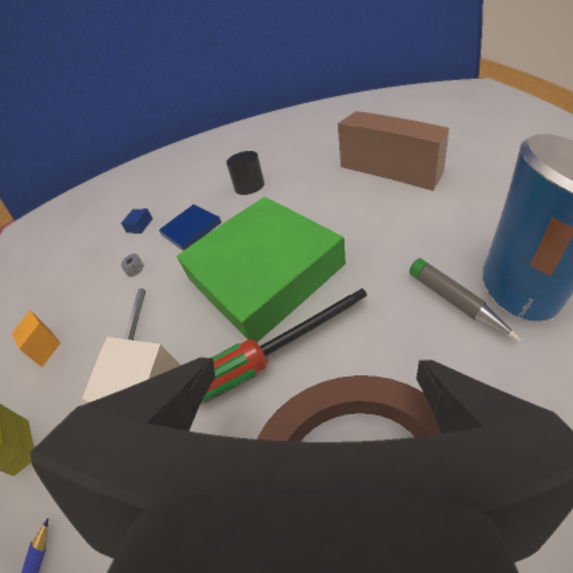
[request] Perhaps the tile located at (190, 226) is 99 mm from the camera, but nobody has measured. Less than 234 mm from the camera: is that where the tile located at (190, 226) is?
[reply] No.
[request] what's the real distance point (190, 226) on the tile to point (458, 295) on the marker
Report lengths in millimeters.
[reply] Roughly 245 mm.
